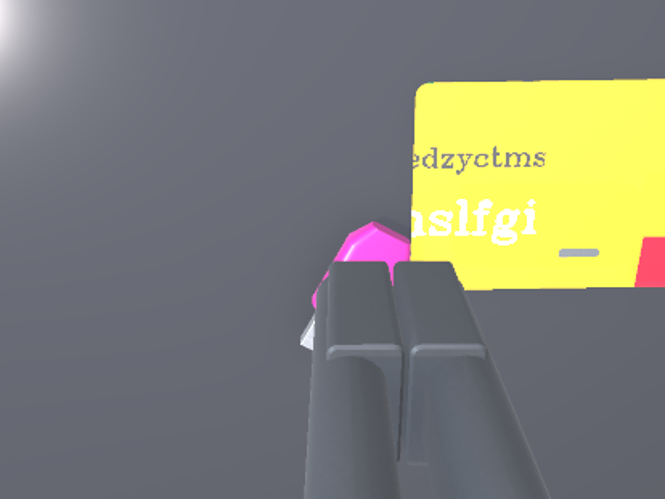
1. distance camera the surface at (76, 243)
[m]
~0.166 meters
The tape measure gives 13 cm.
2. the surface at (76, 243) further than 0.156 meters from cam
No
